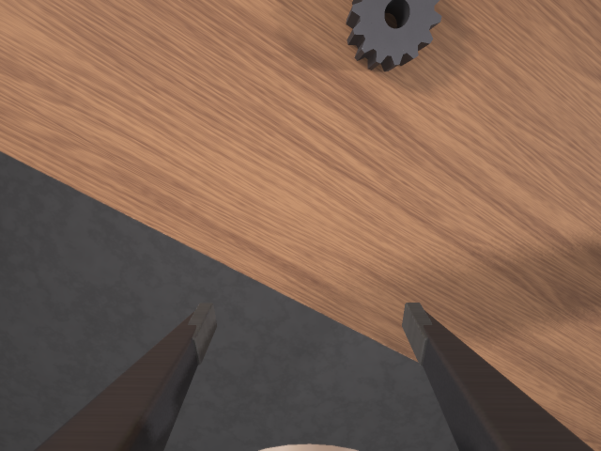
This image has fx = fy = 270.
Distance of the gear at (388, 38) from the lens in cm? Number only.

15.5

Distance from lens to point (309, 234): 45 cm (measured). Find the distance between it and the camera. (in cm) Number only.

45

